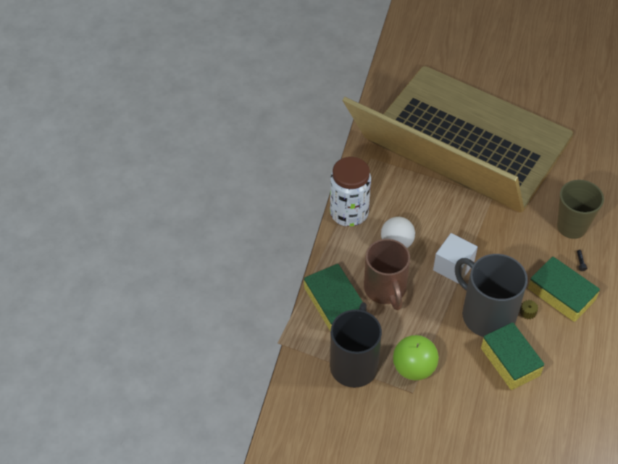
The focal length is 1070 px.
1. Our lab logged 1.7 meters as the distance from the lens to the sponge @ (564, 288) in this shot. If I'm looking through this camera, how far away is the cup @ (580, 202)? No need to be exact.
1.8 meters
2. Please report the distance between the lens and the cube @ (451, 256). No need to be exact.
1.7 meters
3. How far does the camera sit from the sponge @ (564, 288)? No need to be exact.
1.7 meters
